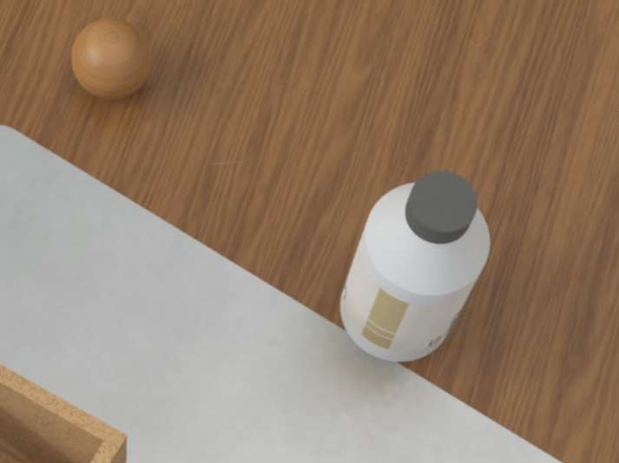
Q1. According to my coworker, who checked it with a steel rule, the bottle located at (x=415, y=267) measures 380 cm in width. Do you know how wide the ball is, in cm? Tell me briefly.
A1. Probably around 4.1 cm.

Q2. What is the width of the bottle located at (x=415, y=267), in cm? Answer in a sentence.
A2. That 380 cm doesn't fit this picture. I'd estimate 5.5 cm.

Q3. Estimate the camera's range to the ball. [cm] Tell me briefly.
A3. Depth: 83.3 cm.

